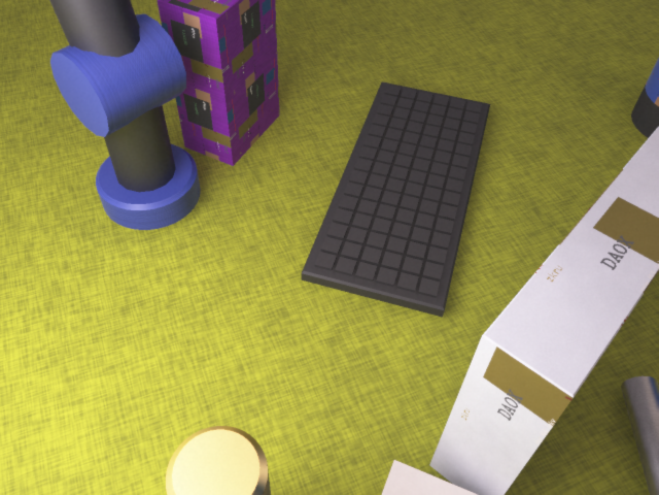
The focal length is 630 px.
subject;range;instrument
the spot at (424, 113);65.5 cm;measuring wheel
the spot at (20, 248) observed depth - 54.5 cm
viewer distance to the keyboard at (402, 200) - 57.4 cm
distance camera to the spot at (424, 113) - 65.5 cm
